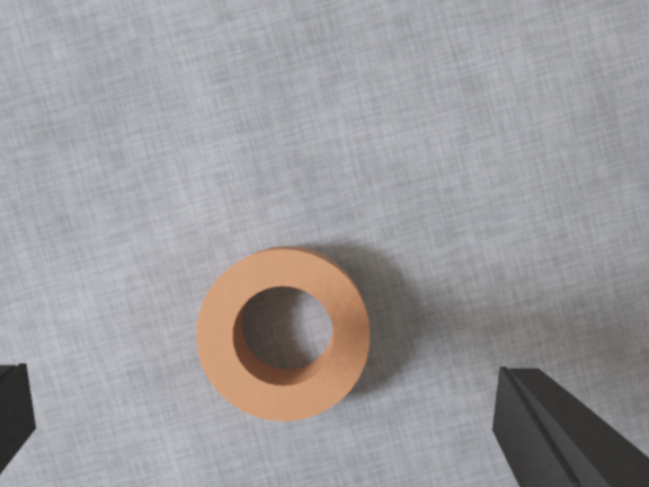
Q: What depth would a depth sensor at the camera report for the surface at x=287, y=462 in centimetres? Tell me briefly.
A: In camera coordinates, the surface at x=287, y=462 has a depth of 20.3 cm.
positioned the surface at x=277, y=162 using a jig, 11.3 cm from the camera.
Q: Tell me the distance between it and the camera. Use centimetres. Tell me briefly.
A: The camera sees the surface at x=277, y=162 at a depth of 11.3 cm.
